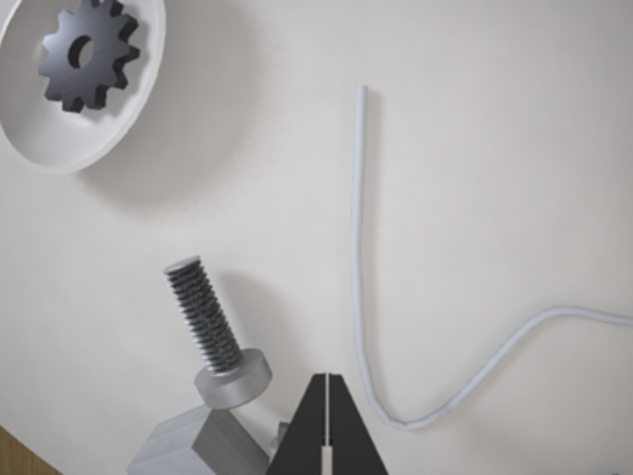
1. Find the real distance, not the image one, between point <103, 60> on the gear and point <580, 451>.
The distance from point <103, 60> on the gear to point <580, 451> is 29.7 centimeters.
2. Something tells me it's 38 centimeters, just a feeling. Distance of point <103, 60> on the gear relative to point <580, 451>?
Measured point to point, point <103, 60> on the gear and point <580, 451> are 29.7 centimeters apart.
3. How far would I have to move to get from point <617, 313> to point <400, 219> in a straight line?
A straight line from point <617, 313> to point <400, 219> would be 11.6 centimeters long.
